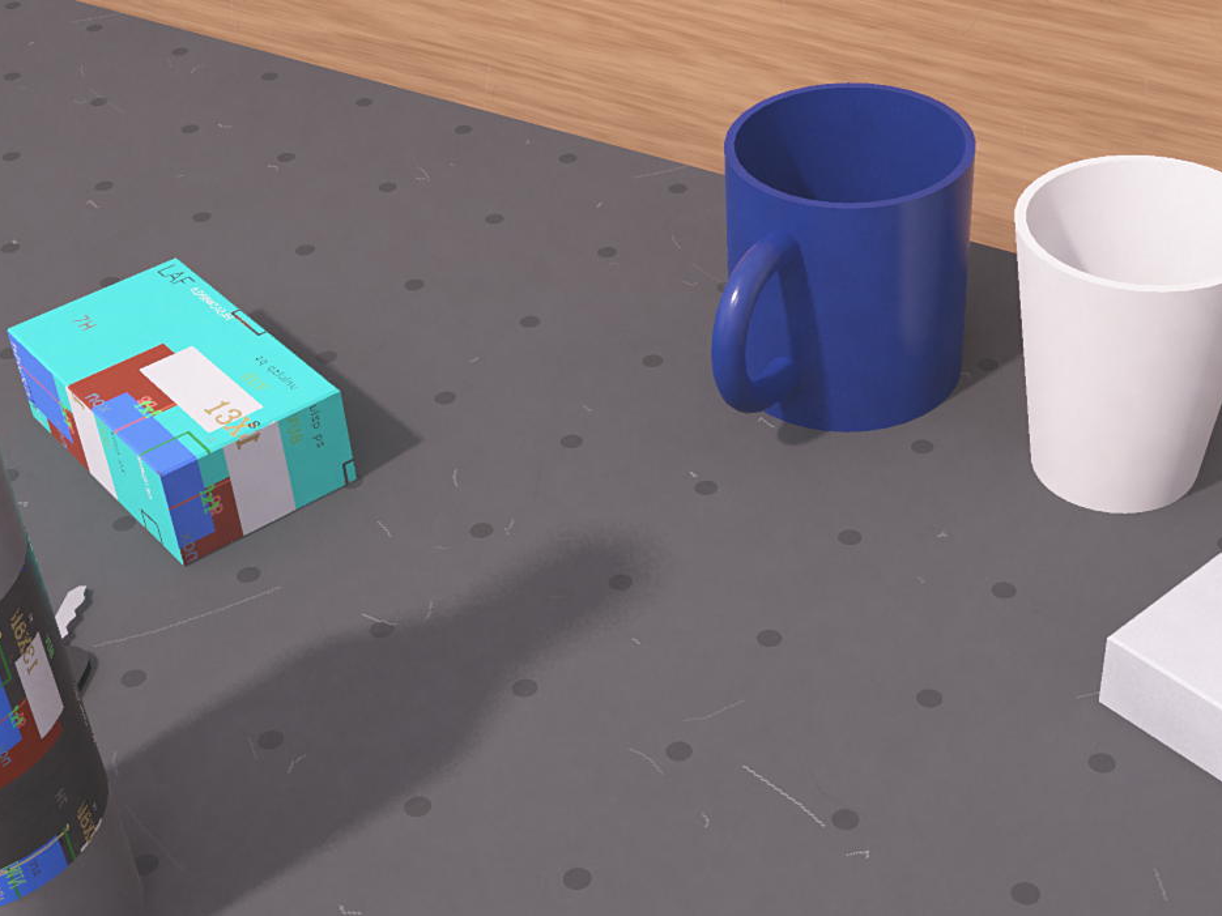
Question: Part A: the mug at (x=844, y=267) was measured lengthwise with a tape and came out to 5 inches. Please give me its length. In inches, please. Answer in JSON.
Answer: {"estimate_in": 5}

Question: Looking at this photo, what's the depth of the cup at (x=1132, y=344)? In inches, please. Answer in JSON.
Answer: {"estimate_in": 24.7}

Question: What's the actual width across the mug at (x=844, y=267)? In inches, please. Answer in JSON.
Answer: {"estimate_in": 3.3}

